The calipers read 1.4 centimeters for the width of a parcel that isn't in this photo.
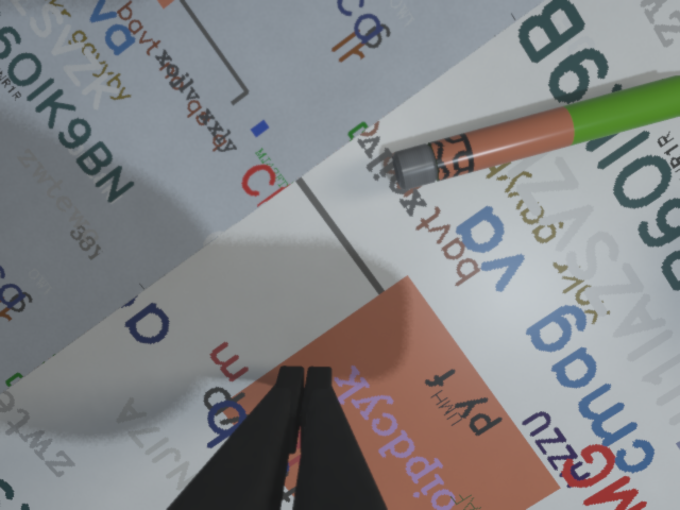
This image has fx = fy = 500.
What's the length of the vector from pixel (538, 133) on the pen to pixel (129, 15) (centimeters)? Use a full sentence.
A string stretched from pixel (538, 133) on the pen to pixel (129, 15) would measure 10.6 centimeters.
